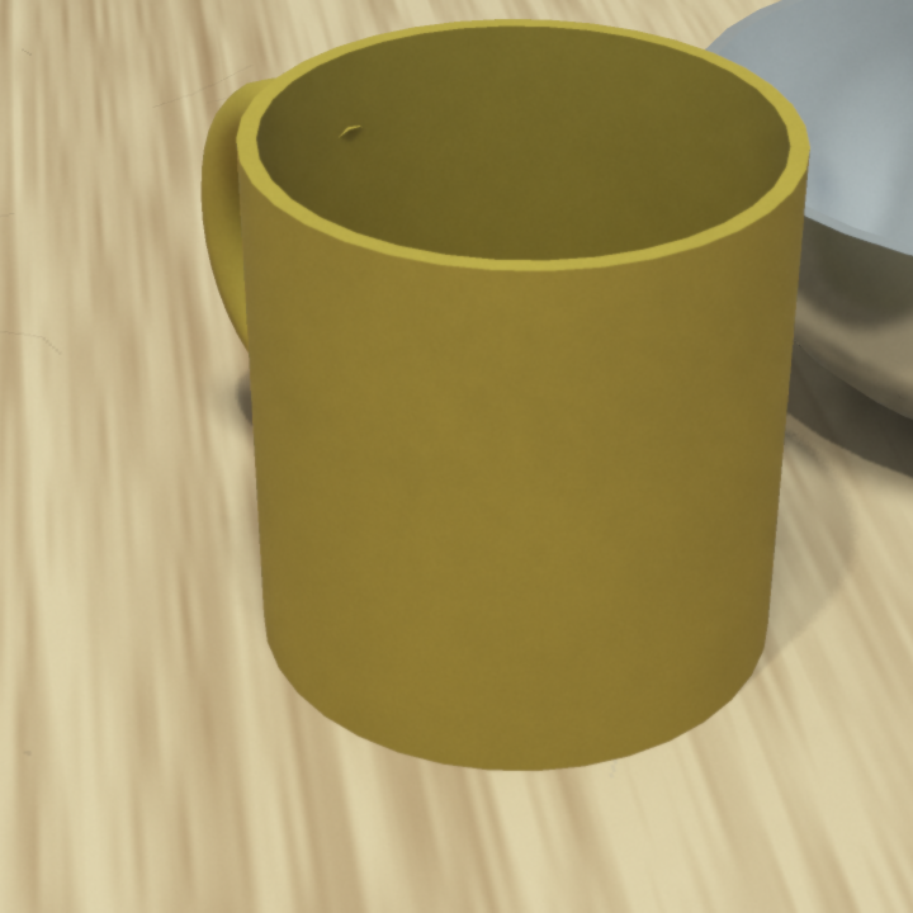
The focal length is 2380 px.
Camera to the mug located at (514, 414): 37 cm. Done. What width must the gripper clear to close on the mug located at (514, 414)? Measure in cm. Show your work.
Distance = 37.0 cm (as stated)
Endpoints: (250, 371), (785, 418)
Span in pixels = sqrt((785 - 250)^2 + (418 - 371)^2) = 537 px
Actual span = distance * span in pixels / focal length = 37.0 * 537 / 2380 = 8.3 cm
